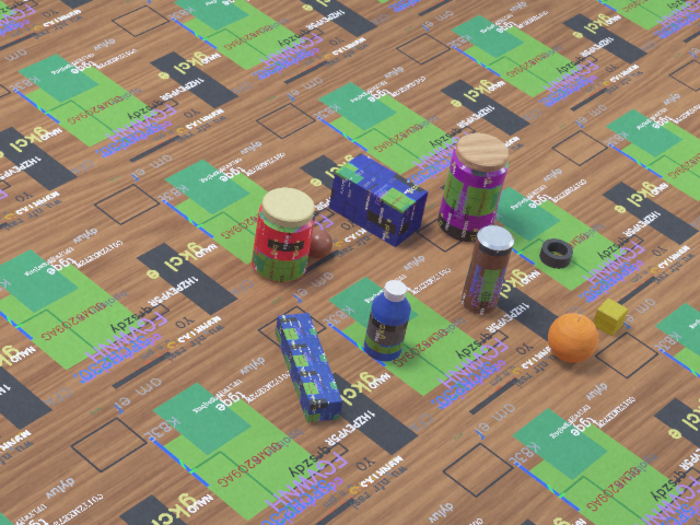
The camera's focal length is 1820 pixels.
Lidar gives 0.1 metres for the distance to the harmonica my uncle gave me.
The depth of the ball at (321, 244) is 2.7 metres.
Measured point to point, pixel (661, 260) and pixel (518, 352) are 0.3 metres apart.
